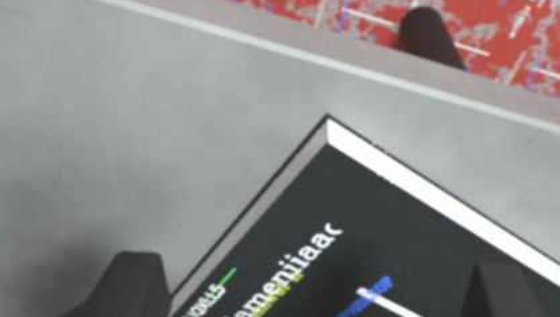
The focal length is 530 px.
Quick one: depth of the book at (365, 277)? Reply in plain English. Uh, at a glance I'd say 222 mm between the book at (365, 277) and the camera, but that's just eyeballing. 223 mm from the camera.
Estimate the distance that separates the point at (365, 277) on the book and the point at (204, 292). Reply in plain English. Approximately 71 mm.
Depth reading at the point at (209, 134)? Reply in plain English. Looks like 210 mm.
